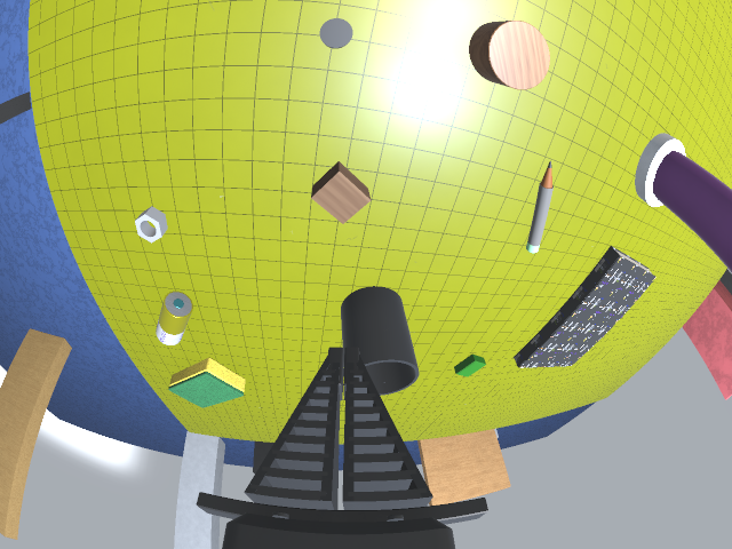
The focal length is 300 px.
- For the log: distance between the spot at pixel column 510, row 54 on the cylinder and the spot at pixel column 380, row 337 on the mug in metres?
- 0.233 m
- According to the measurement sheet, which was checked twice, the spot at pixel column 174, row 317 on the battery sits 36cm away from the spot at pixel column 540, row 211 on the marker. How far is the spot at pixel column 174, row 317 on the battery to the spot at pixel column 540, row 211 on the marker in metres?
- 0.36 m
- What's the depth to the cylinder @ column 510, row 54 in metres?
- 0.134 m
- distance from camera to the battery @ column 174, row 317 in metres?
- 0.251 m
